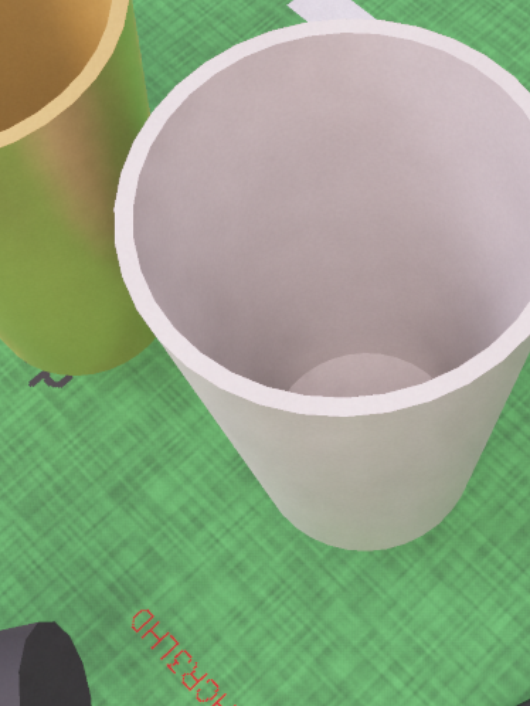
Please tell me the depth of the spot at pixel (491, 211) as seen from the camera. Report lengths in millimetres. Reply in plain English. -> In camera coordinates, the spot at pixel (491, 211) has a depth of 228 millimetres.
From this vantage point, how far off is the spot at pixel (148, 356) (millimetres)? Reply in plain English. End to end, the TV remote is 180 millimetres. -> Relative to the camera, the spot at pixel (148, 356) sits at a depth of 311 millimetres.
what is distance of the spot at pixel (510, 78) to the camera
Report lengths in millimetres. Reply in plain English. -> The camera sees the spot at pixel (510, 78) at a depth of 203 millimetres.
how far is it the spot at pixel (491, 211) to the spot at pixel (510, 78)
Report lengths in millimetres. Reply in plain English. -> Measured in 3D, the distance from the spot at pixel (491, 211) to the spot at pixel (510, 78) is 31 millimetres.
